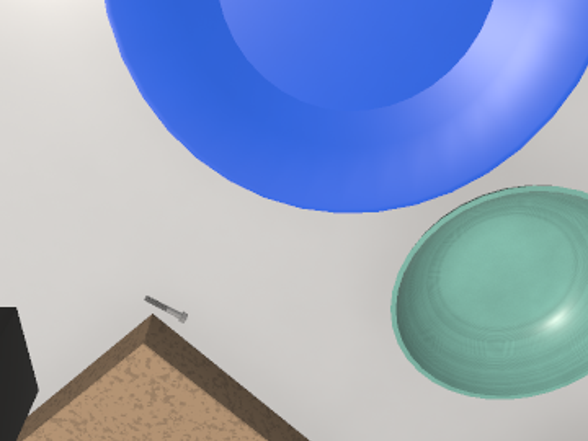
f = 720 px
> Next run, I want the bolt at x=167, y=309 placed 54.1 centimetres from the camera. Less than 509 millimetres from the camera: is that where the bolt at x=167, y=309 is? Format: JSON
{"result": true}
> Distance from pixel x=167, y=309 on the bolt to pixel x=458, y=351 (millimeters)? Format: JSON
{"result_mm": 180}
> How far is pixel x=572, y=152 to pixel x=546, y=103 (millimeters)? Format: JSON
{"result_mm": 49}
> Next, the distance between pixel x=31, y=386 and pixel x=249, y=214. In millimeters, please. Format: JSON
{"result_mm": 303}
